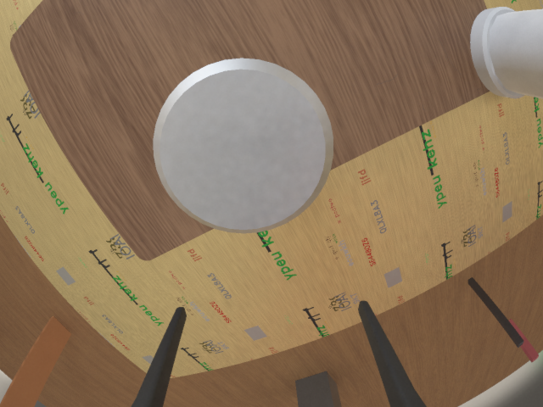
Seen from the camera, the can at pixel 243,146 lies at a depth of 9 cm.
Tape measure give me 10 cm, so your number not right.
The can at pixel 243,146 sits 10 cm from the camera.
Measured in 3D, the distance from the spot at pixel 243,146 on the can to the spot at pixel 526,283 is 287 cm.
